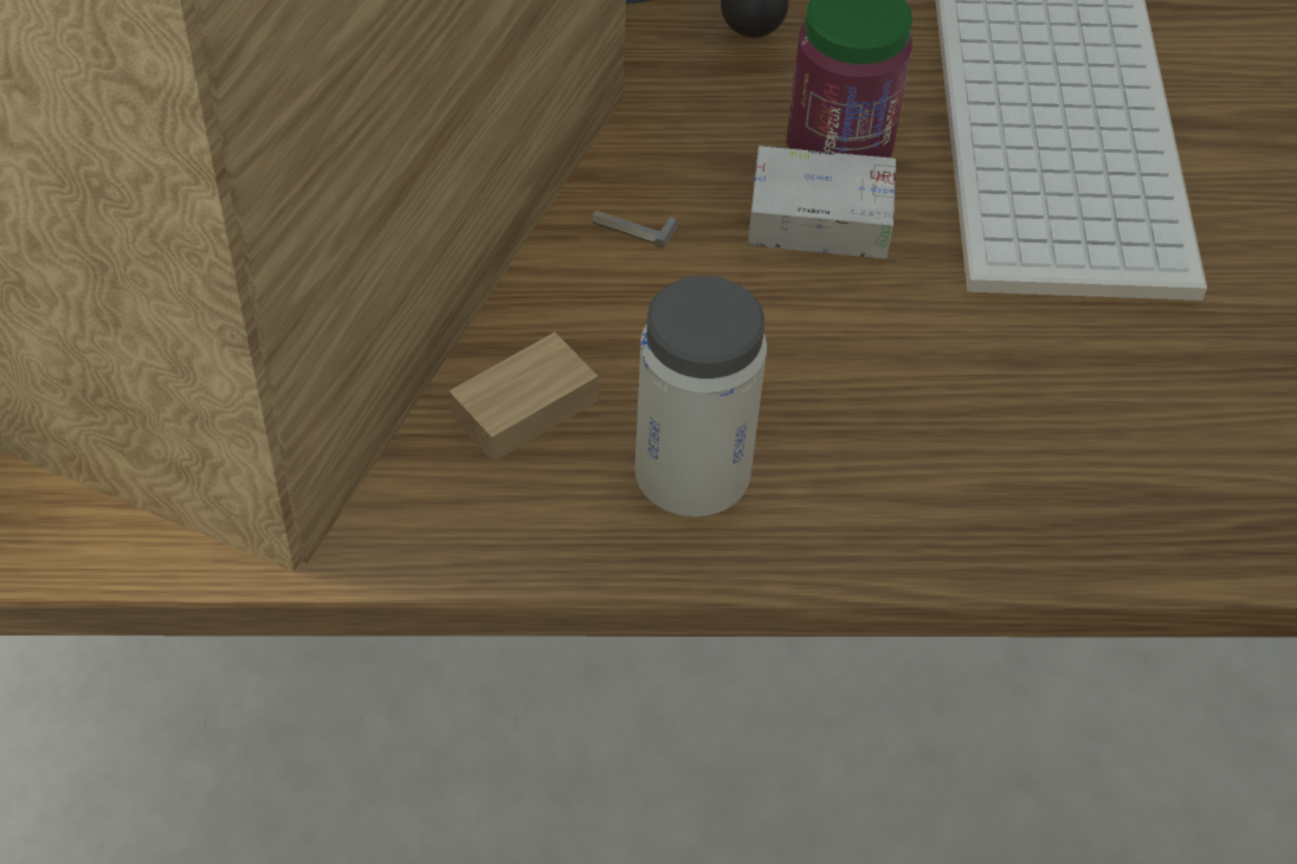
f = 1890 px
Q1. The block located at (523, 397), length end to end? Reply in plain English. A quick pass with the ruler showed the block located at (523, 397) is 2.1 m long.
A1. That 2.1 m doesn't fit this picture. I'd estimate 0.074 m.

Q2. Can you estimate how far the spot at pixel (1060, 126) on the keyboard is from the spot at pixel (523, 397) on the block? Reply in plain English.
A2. Straight line: 0.381 m.

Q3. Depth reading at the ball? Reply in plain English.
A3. About 1.165 m from the camera.

